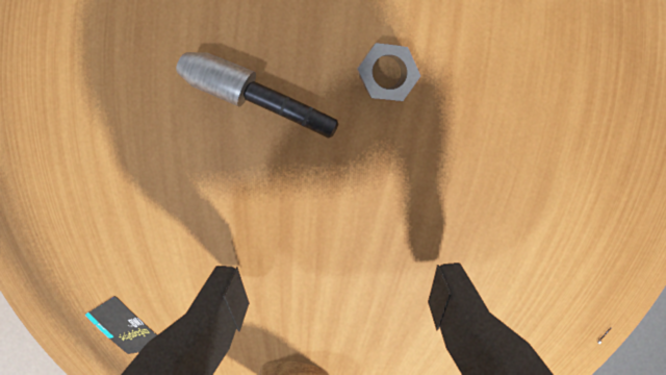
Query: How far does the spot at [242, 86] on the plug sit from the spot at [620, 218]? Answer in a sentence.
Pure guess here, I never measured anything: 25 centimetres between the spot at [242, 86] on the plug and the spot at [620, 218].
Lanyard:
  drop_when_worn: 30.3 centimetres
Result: My estimate is 21.4 centimetres.
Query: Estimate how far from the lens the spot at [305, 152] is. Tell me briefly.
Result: Roughly 9 centimetres.
